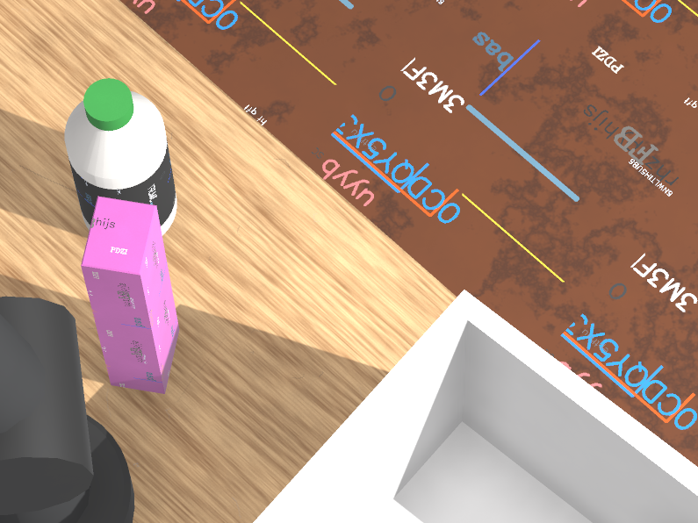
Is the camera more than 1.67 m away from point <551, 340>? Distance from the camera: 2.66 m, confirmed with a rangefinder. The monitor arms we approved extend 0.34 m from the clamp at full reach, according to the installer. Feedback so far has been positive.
Yes.
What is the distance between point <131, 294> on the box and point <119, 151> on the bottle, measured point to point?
0.12 m.
